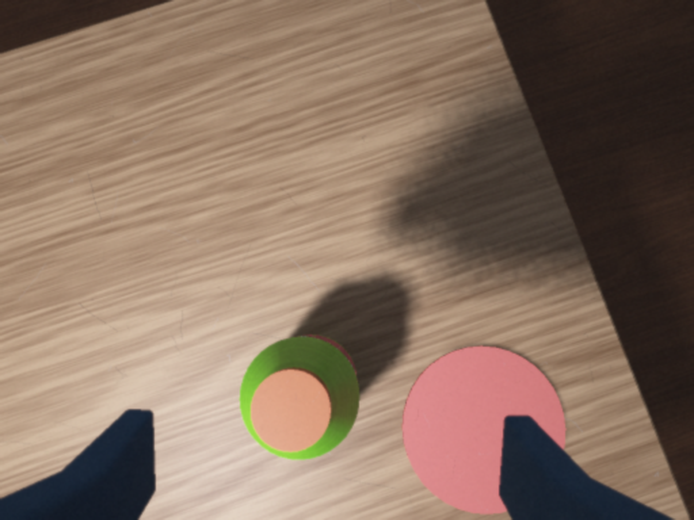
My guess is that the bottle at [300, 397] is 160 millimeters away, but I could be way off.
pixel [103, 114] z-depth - 344 millimeters
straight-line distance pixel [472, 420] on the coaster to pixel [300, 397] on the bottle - 153 millimeters
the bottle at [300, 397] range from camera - 201 millimeters
